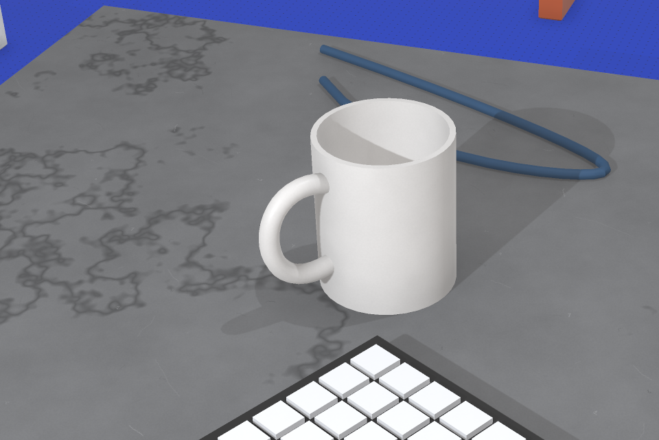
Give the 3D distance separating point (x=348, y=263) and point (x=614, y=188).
7 in.
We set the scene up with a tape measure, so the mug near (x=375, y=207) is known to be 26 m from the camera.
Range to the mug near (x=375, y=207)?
About 26 in, going by the photo. Is 26 m a typo?
